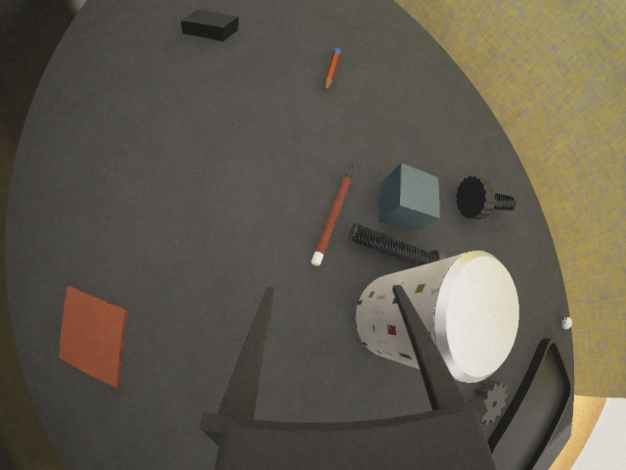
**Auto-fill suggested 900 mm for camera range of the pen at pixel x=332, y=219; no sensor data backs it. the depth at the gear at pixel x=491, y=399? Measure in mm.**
190 mm

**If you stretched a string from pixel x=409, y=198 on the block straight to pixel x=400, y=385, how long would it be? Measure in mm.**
168 mm

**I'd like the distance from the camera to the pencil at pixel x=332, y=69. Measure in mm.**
267 mm

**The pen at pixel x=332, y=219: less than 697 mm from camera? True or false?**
true

